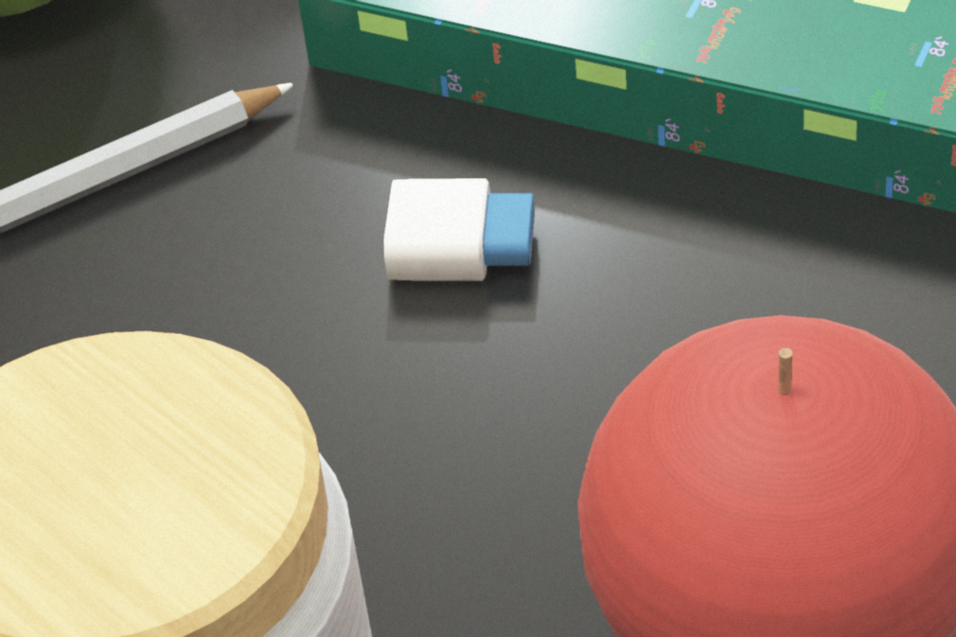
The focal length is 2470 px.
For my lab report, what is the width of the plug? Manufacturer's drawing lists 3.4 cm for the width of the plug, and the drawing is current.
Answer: Width-wise, the plug comes in at 3.4 cm.
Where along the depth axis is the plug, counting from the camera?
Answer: The camera sees the plug at a depth of 56.8 cm.
